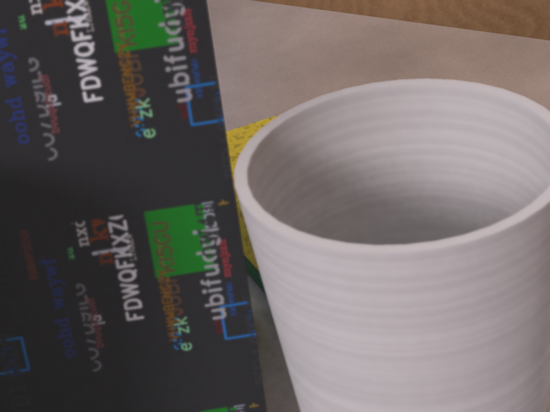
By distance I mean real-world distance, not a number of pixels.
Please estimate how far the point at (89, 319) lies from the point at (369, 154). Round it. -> 8 centimeters
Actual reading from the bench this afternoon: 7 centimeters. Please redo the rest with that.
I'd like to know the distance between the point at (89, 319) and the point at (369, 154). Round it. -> 7 centimeters
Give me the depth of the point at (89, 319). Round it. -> 37 centimeters
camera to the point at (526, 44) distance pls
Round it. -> 55 centimeters
